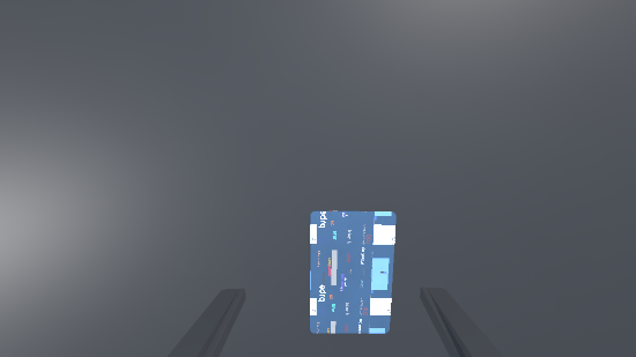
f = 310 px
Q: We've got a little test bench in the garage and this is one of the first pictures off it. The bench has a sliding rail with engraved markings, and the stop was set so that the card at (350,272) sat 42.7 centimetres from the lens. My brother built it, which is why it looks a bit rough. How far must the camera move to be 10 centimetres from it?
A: 32.7 centimetres
